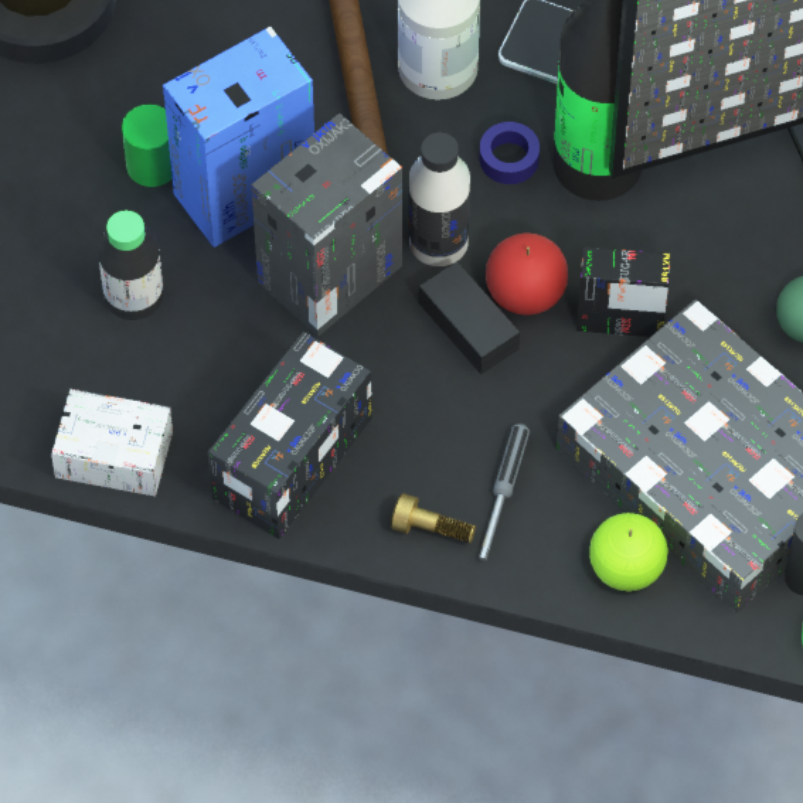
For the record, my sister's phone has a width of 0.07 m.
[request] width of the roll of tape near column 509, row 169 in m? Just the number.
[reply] 0.05
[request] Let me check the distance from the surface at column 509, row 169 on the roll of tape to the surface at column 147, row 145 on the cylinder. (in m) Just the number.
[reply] 0.3
